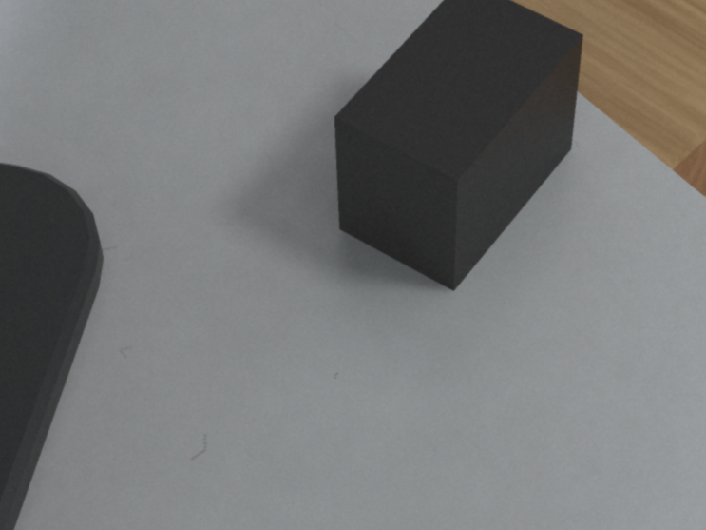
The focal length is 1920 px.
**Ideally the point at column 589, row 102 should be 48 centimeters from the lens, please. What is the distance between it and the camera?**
Roughly 45.3 centimeters

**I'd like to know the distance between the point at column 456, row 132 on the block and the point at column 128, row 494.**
Roughly 10 centimeters

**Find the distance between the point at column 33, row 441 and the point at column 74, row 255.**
Roughly 4.6 centimeters

